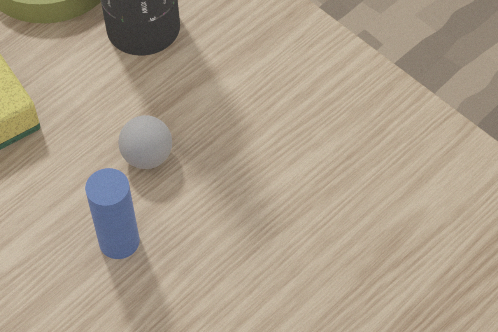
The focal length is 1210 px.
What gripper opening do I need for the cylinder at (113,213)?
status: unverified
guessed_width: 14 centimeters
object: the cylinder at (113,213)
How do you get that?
Depth ≈ 82.8 cm
Endpoints: (92, 218), (133, 208)
Span in the image = √((133 - 92)² + (218 - 208)²) = 42 px
True span = depth · span in the image / focal length = 82.8 · 42 / 1210 = 2.9 cm
